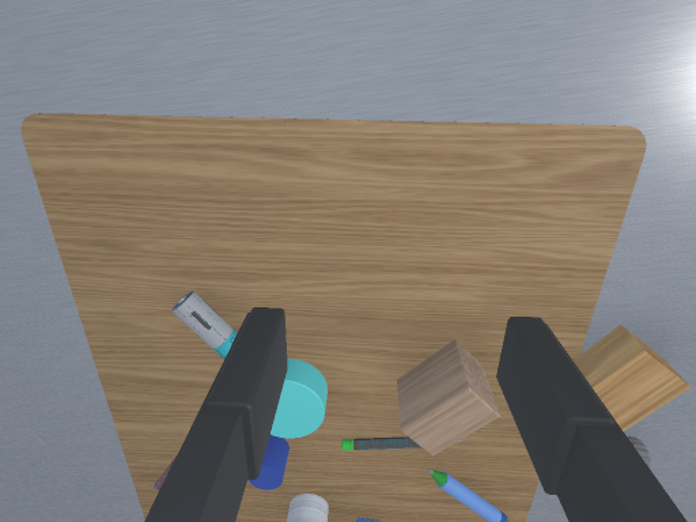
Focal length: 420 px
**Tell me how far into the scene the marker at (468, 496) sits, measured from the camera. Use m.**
Approximately 0.336 m.

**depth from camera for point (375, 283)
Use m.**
Around 0.267 m.

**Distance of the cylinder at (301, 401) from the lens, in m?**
Depth: 0.284 m.

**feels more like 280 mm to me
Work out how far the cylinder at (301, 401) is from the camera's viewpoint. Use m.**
Approximately 0.284 m.

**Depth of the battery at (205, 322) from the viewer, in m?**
Roughly 0.267 m.

